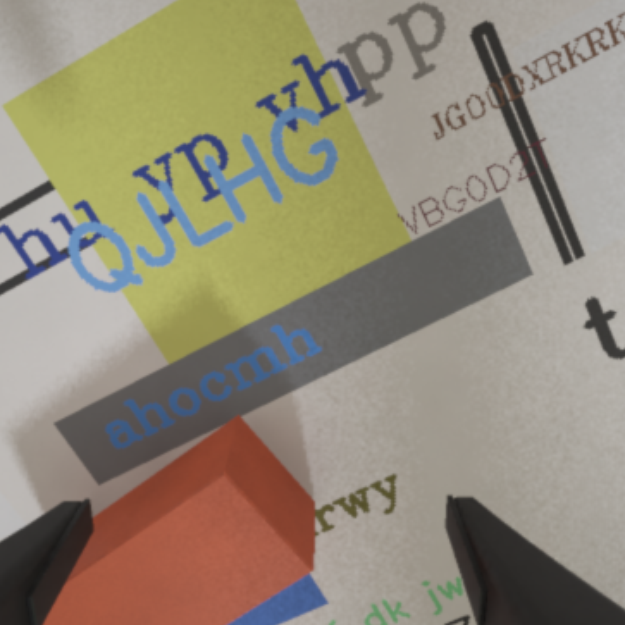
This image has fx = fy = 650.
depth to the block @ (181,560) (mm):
173
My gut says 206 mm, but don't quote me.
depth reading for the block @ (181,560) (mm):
173
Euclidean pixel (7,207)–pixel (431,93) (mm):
118
